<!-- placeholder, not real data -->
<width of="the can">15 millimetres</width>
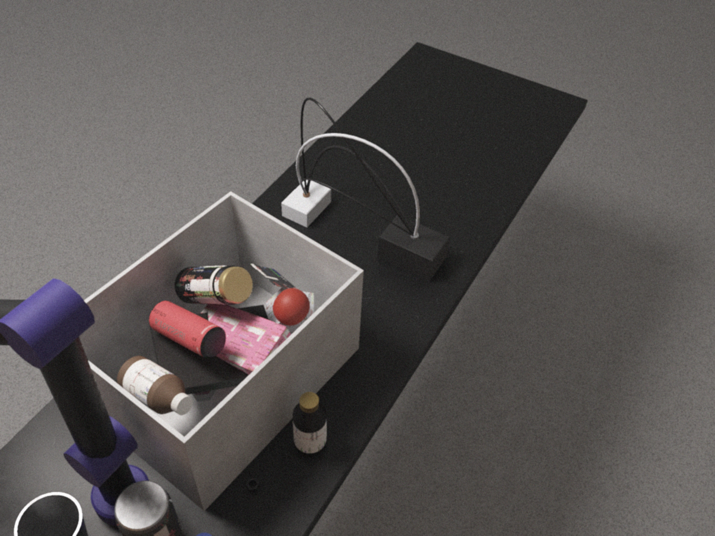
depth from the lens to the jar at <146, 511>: 997 millimetres.
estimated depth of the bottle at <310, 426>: 1143 millimetres.
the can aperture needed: 51 millimetres.
